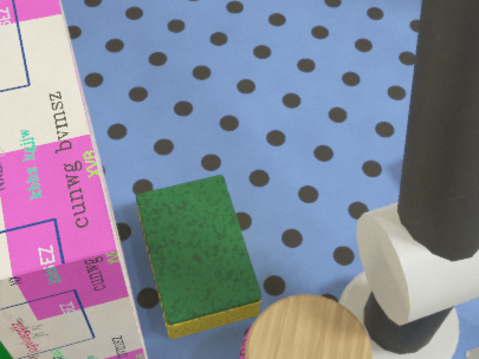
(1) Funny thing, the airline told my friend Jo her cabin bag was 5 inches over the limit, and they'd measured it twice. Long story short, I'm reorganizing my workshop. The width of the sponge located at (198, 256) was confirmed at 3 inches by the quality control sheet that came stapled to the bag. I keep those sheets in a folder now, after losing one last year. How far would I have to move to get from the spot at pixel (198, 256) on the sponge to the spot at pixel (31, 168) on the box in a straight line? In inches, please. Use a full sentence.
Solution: The direct distance between the spot at pixel (198, 256) on the sponge and the spot at pixel (31, 168) on the box works out to 12 inches.
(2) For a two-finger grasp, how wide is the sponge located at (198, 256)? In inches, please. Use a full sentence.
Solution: In reality, the sponge located at (198, 256) is 3 inches wide.
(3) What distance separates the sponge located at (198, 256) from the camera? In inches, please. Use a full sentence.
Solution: In camera coordinates, the sponge located at (198, 256) has a depth of 24 inches.
